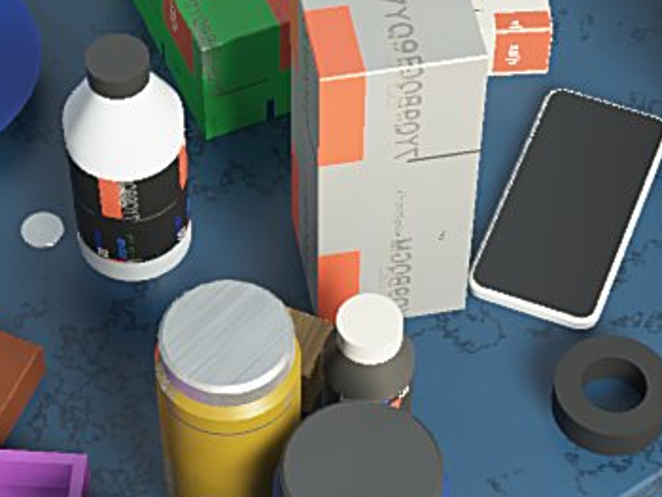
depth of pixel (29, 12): 1258 mm
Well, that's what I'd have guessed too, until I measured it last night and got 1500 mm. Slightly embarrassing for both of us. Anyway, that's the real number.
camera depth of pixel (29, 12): 1500 mm
